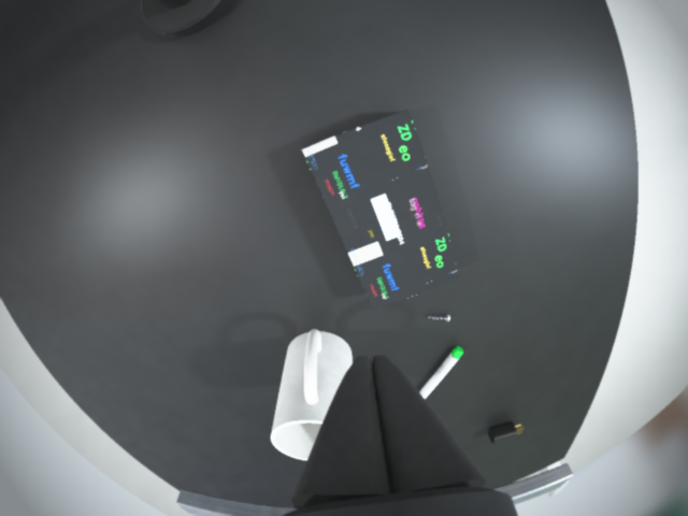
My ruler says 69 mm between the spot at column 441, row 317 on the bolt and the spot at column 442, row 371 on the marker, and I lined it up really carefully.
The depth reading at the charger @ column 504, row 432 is 334 mm.
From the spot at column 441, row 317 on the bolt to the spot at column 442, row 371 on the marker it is 69 mm.
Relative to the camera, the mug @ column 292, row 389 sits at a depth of 205 mm.
